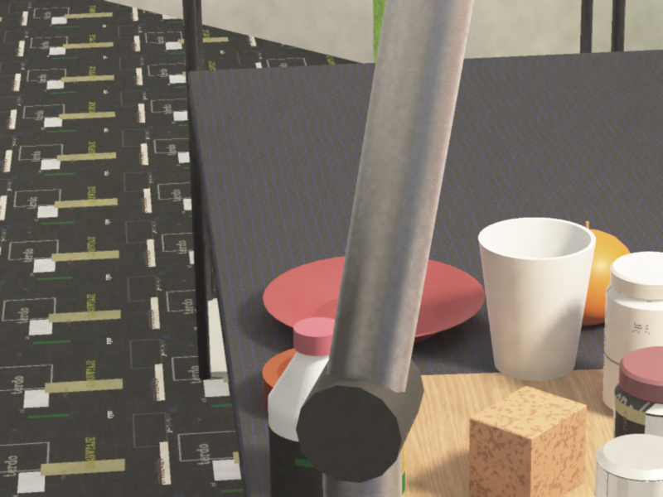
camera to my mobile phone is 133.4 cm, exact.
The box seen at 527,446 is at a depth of 138.3 cm.
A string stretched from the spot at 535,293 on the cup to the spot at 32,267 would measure 209.2 cm.
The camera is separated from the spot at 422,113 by 110.9 cm.
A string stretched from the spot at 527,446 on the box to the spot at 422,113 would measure 34.8 cm.
